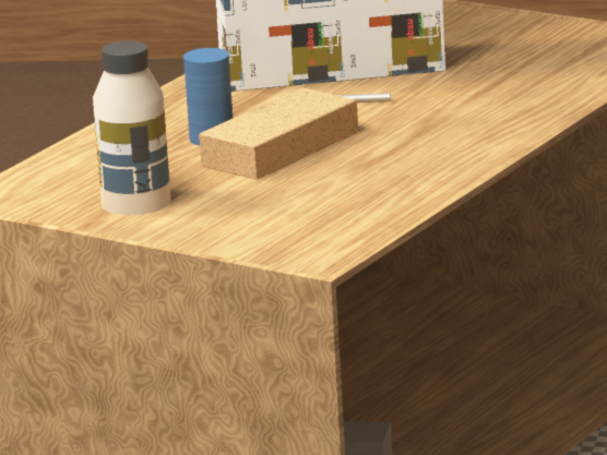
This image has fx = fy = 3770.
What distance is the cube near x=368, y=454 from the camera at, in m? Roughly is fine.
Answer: 2.6
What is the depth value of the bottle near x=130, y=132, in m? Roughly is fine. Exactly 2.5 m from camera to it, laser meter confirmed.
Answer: 2.5
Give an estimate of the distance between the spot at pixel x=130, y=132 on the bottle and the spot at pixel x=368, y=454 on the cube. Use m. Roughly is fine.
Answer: 0.3
